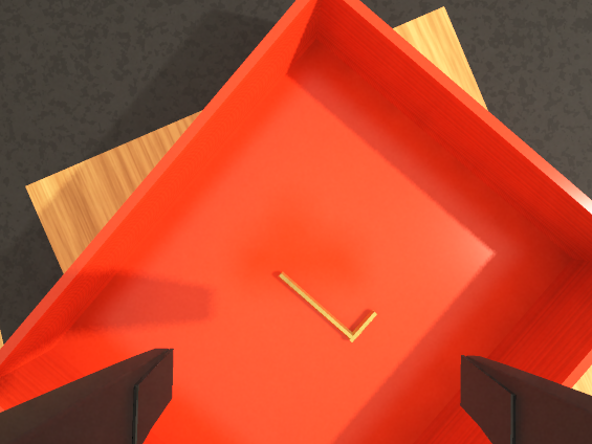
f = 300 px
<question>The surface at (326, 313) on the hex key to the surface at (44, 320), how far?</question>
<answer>15.1 cm</answer>
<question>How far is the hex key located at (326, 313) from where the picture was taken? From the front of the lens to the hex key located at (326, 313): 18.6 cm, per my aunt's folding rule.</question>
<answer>18.6 cm</answer>
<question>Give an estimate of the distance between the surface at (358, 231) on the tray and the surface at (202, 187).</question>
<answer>10.3 cm</answer>
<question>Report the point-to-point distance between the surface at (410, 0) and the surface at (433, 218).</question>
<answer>14.1 cm</answer>
